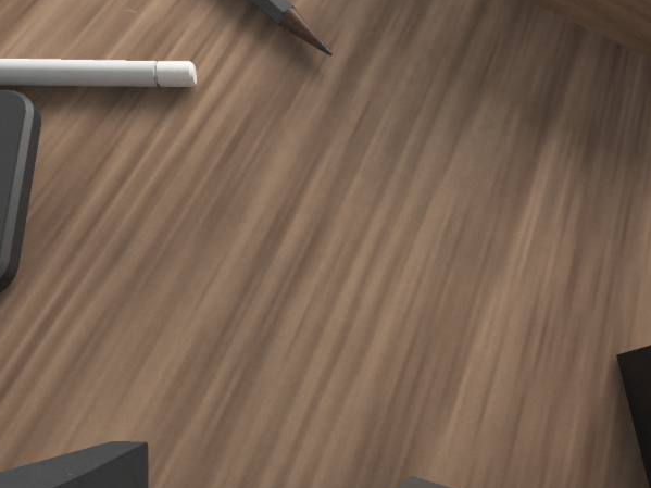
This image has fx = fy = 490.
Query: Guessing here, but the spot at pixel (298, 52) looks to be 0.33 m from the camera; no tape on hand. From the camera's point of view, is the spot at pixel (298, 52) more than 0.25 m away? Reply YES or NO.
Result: NO
